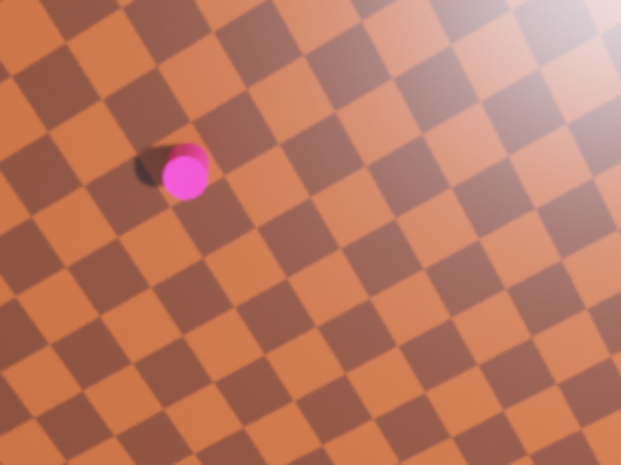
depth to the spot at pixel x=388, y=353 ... 42.1 centimetres
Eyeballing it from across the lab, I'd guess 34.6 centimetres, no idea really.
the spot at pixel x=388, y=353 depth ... 42.1 centimetres
